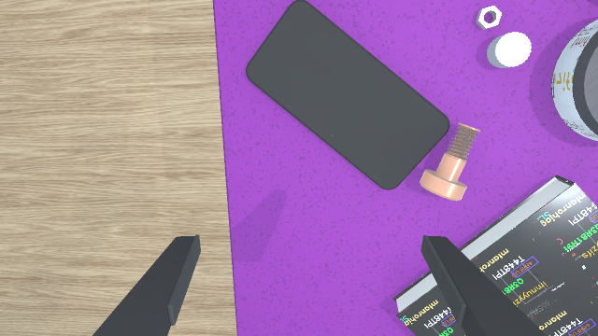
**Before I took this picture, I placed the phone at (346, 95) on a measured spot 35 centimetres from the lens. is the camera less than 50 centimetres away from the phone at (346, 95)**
Yes.

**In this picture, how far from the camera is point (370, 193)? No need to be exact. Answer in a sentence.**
Point (370, 193) has a depth from the camera of 38 centimetres.

